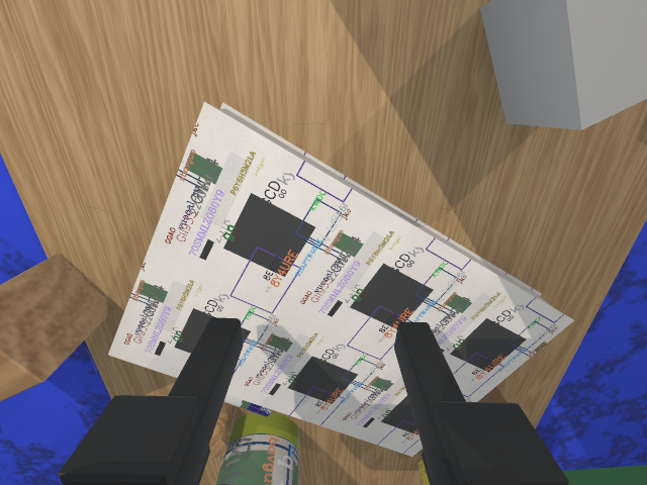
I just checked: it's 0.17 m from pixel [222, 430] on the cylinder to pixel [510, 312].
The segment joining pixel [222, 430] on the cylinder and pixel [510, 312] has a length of 0.17 m.
